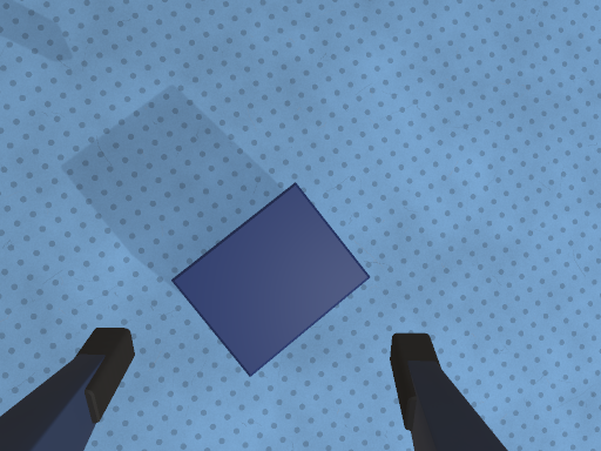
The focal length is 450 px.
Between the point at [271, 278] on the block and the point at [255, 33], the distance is 13.1 cm.
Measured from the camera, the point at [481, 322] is 24.3 cm away.
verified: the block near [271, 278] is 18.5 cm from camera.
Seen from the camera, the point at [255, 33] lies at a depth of 23.4 cm.
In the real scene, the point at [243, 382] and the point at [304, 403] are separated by 3.3 cm, point to point.
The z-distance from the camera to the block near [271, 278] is 18.5 cm.
